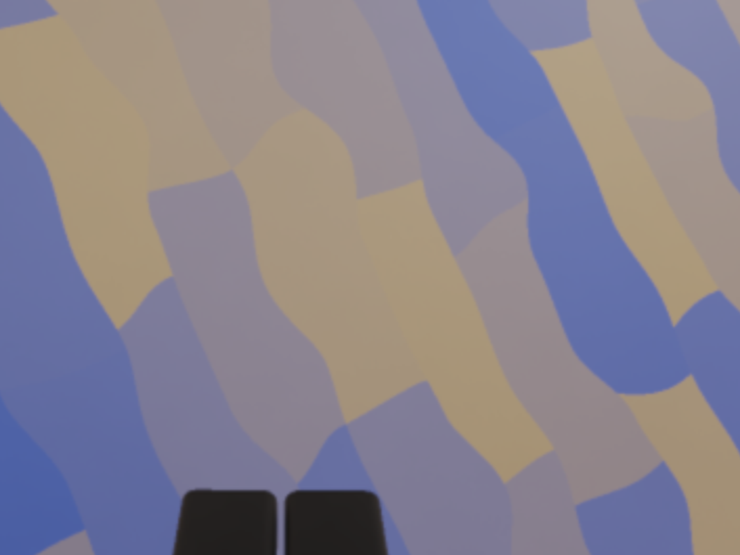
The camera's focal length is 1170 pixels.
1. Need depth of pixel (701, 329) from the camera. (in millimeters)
191 millimetres
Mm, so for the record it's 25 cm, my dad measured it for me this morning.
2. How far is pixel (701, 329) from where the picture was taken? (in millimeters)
250 millimetres
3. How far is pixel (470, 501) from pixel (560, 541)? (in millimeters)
20 millimetres
